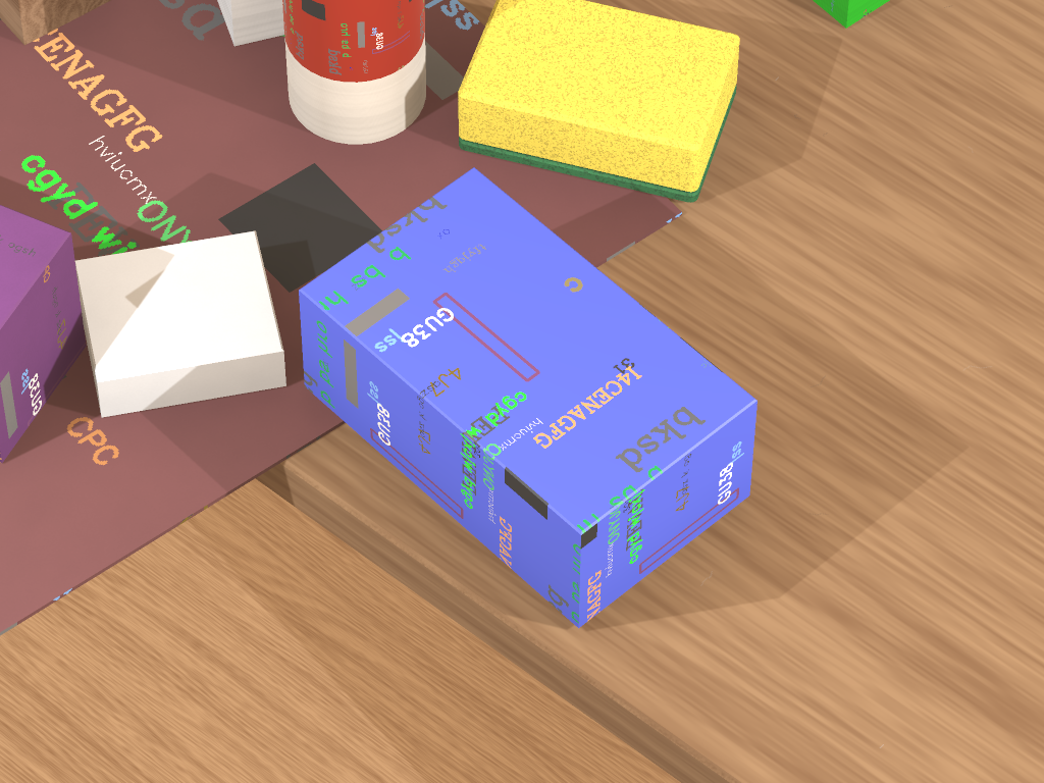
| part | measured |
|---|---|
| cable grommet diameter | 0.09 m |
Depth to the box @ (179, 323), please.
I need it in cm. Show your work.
Actual size ≈ 7.7 cm
Opposite edges: (87, 339), (274, 307)
Size in pixels = √((274 - 87)² + (339 - 307)²) = 190 px
Focal length ≈ 4090 px
Distance = focal length × actual size / size in pixels = 4090 × 7.7 / 190 = 165.8 cm
